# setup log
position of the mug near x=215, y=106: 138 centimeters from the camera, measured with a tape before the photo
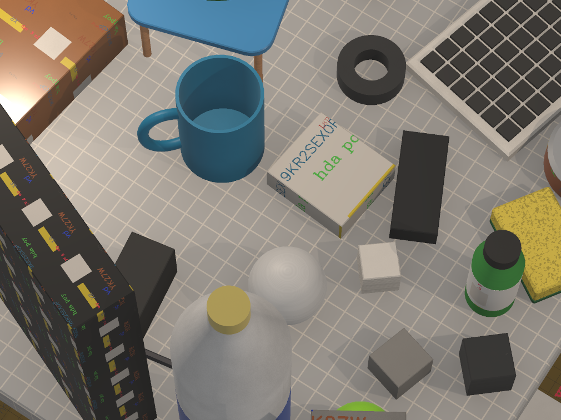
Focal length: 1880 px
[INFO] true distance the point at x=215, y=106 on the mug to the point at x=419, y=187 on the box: 16 centimeters
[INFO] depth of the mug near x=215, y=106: 138 centimeters
